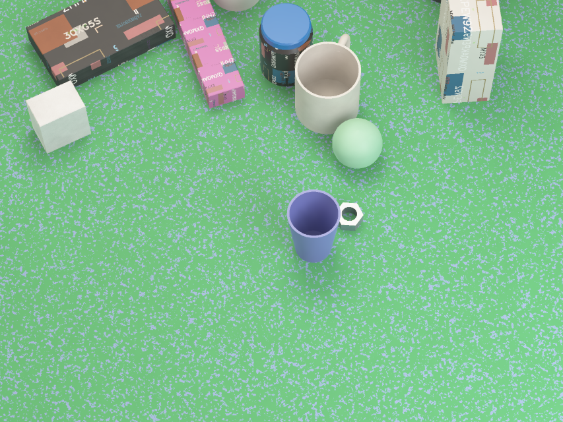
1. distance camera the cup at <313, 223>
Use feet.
7.6
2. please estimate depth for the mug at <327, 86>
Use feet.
8
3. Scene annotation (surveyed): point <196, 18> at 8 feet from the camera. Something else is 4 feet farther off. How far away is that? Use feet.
12
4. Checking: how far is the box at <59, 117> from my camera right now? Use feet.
7.6
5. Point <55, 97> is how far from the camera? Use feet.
7.7
